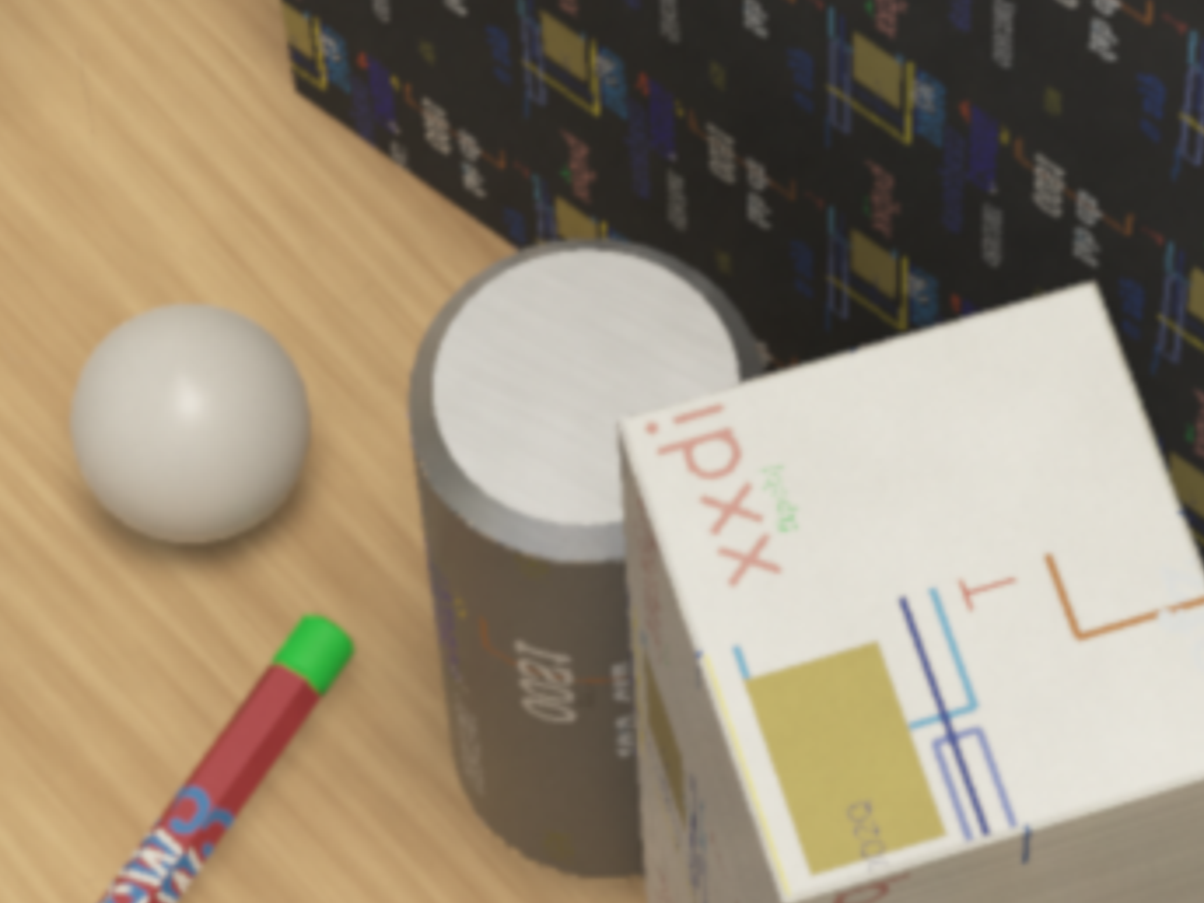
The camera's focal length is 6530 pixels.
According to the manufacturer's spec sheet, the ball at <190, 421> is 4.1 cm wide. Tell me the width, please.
4.1 cm

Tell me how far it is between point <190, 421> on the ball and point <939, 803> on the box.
24.9 cm

